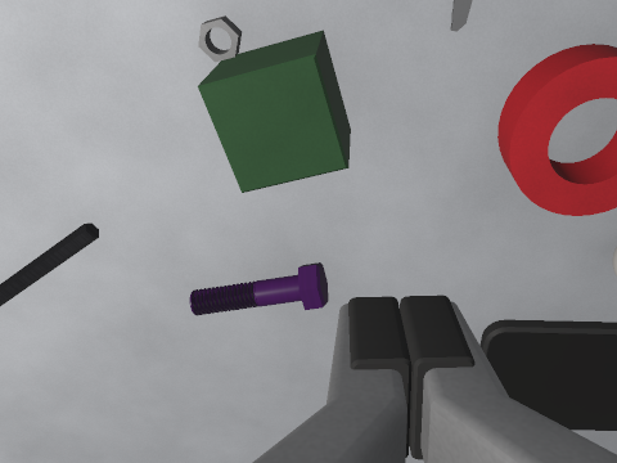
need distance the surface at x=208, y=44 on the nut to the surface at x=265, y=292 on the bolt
approx. 0.103 meters
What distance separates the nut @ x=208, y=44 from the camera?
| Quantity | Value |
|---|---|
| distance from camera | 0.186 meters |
0.186 meters
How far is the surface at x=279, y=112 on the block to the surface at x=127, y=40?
approx. 0.071 meters
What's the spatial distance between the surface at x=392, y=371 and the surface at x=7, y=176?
approx. 0.208 meters
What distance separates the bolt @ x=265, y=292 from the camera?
approx. 0.229 meters
